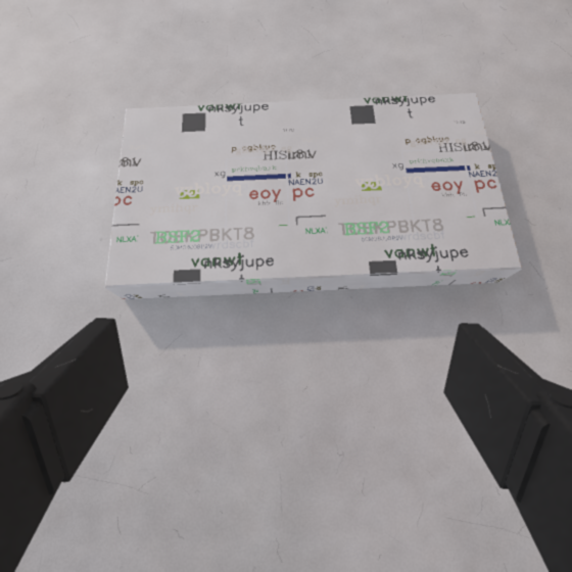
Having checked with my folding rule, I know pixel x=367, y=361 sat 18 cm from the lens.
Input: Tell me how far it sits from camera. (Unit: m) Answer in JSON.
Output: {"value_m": 0.18}
